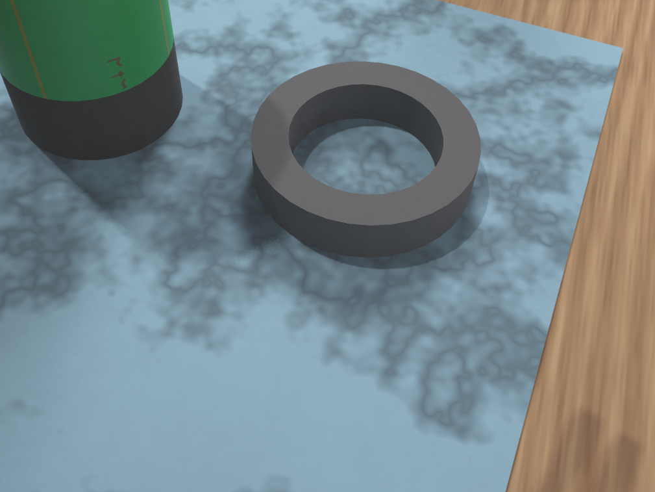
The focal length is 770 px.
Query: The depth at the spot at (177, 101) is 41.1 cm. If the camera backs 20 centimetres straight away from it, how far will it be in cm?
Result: 61.1 centimetres
